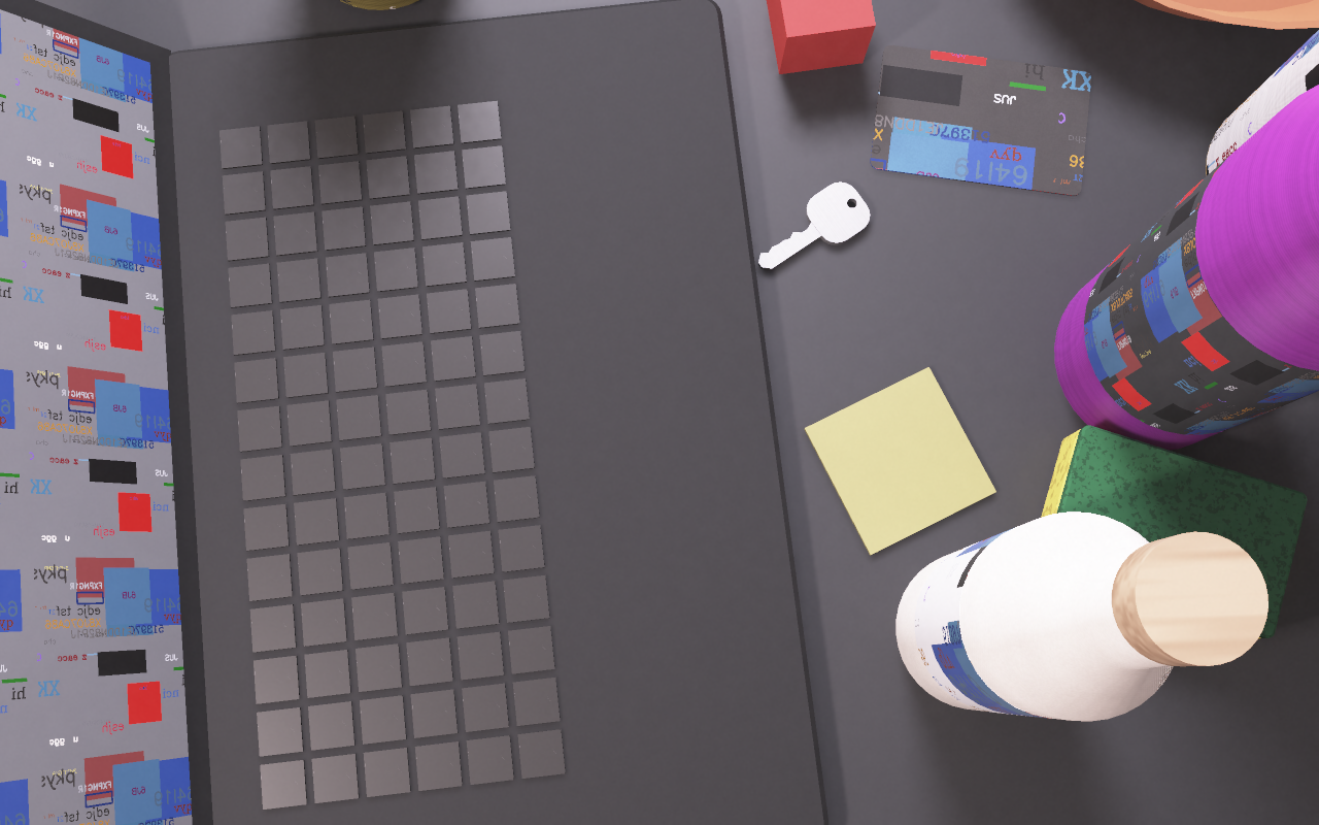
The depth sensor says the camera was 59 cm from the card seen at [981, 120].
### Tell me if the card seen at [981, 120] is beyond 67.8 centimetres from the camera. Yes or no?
No.

